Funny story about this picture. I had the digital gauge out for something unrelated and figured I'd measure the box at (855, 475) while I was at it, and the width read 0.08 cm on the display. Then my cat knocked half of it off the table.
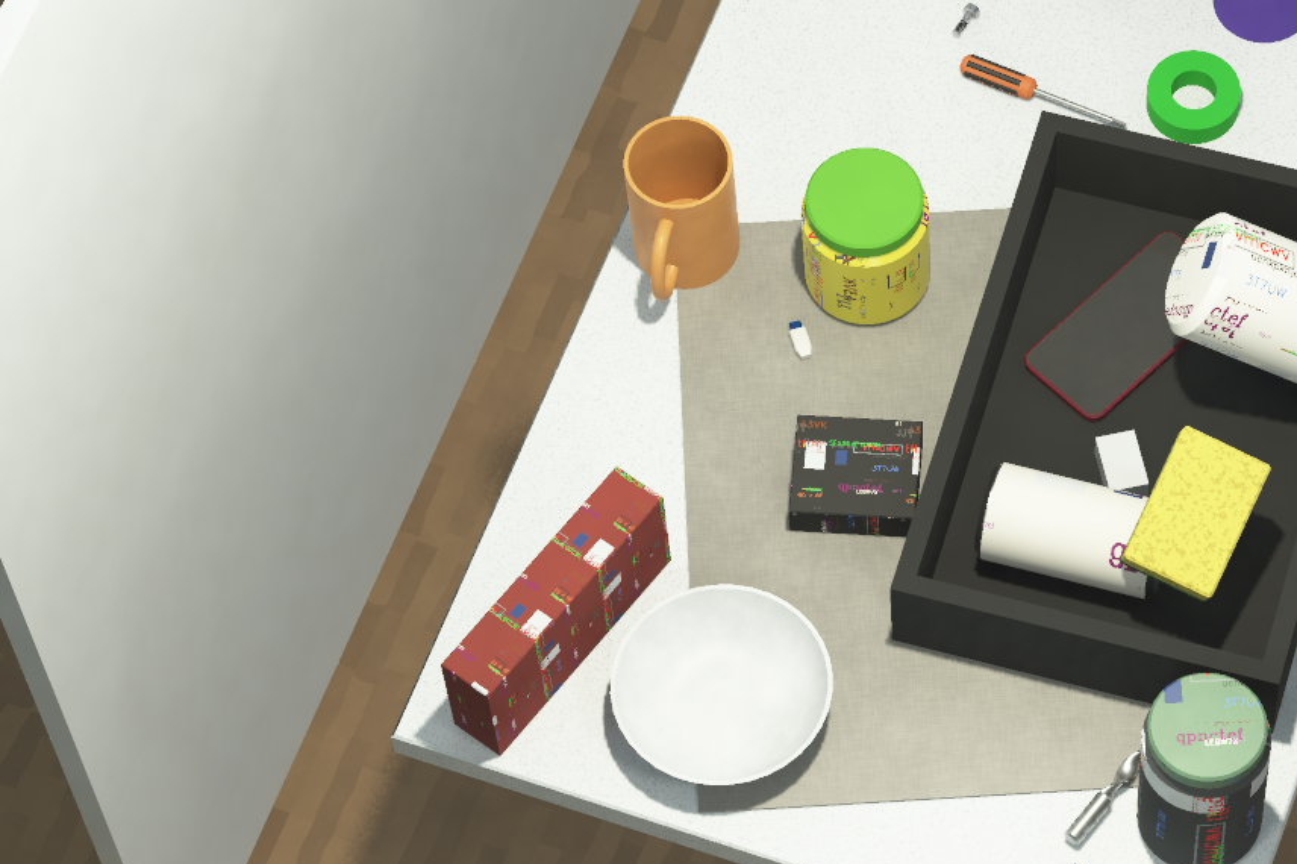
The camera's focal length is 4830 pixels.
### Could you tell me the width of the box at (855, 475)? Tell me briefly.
I think there's been a mix-up: it looks like 0.08 meters, not 0.08 cm.

